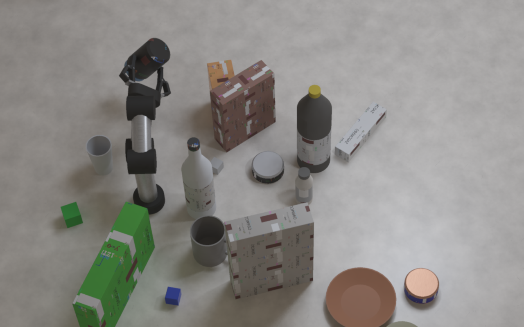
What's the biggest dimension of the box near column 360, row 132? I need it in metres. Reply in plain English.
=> I'd say 0.19 m.
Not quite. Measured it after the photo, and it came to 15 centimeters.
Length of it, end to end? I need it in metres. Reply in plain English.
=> I'll go with the given 0.15 m.
